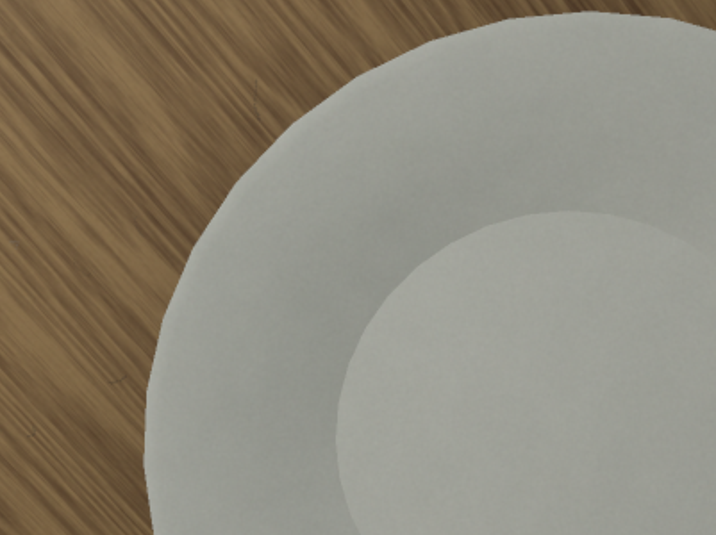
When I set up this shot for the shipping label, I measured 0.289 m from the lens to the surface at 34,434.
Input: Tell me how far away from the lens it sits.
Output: 0.289 m
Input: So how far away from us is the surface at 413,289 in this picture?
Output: ~0.277 m
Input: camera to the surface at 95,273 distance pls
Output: ~0.283 m
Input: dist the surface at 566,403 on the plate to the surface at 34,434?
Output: ~0.159 m
